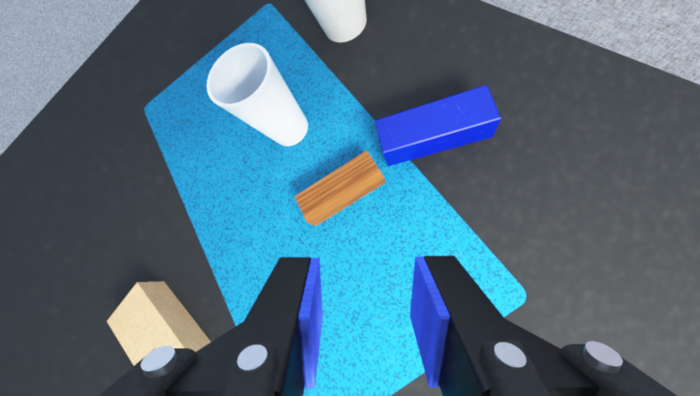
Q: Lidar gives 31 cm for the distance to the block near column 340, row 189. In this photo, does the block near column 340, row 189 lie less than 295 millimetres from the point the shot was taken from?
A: no
